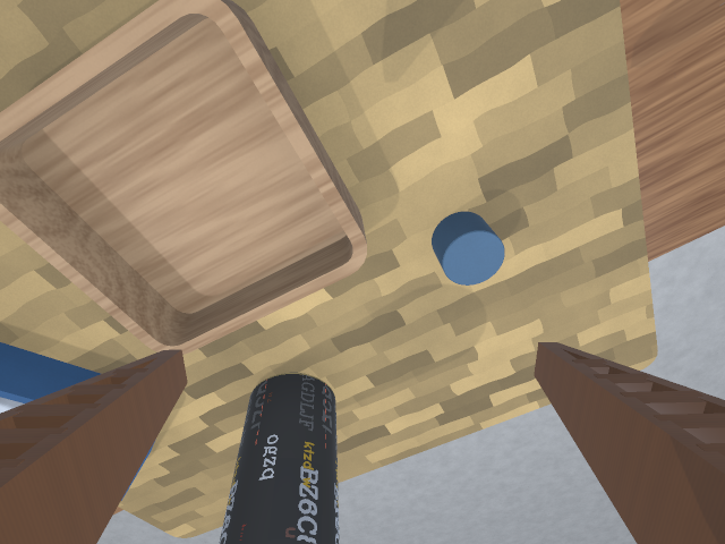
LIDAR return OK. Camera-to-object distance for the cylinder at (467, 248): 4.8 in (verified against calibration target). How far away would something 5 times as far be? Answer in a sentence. That comes to 24 in.
